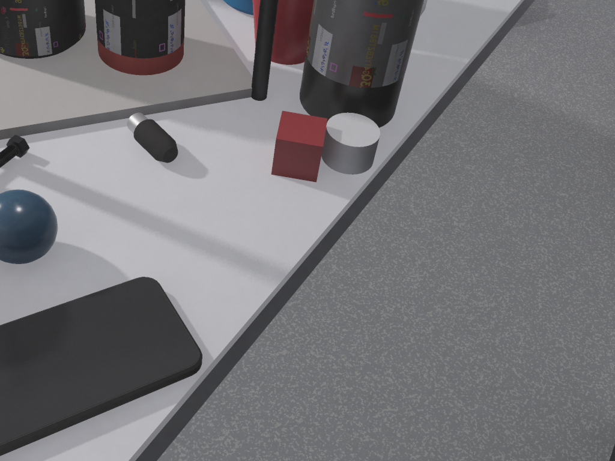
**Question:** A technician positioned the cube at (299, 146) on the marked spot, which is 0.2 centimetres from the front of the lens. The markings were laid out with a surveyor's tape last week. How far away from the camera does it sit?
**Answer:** I think there's been a mix-up: it looks like 53.1 centimetres, not 0.2 centimetres.

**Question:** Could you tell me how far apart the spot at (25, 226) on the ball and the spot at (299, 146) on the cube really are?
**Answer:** 18.4 centimetres

